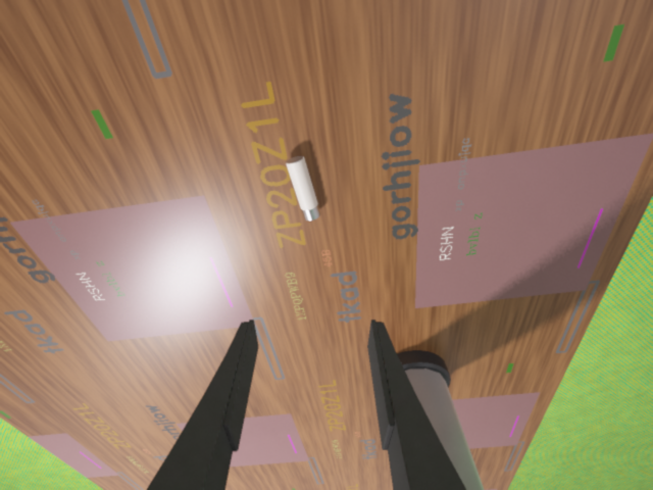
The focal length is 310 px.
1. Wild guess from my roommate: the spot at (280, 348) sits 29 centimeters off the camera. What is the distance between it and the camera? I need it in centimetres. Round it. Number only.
37
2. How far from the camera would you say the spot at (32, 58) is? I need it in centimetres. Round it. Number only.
20
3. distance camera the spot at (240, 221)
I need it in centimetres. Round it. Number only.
27
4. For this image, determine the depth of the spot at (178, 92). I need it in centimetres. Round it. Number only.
21
